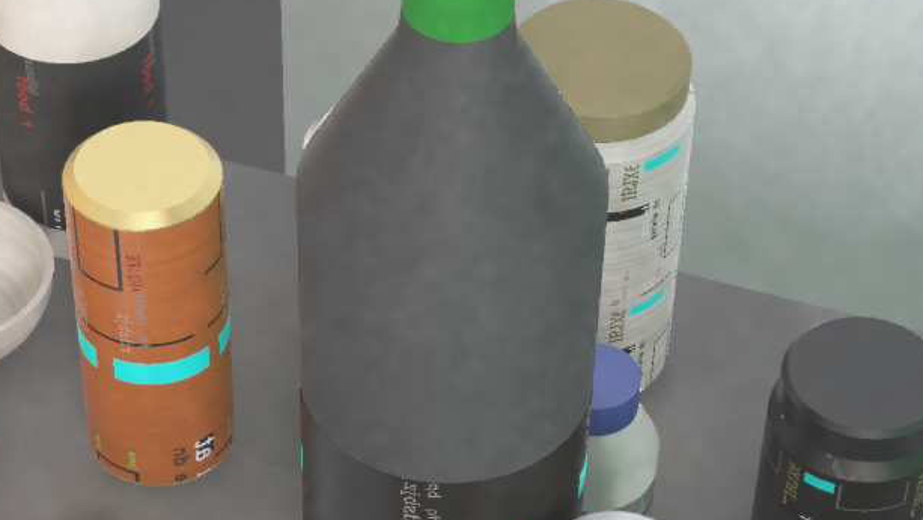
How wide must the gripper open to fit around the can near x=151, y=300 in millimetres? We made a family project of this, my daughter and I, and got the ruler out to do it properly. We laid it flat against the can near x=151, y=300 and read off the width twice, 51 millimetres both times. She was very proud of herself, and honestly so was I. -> 51
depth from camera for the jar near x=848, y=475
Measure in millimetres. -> 921
